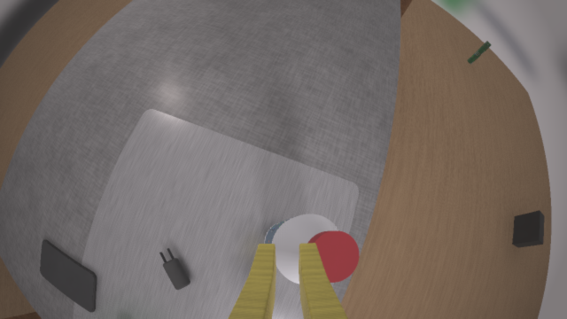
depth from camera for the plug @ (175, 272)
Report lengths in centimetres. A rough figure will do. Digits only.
22

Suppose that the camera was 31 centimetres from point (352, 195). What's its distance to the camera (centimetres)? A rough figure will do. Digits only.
31

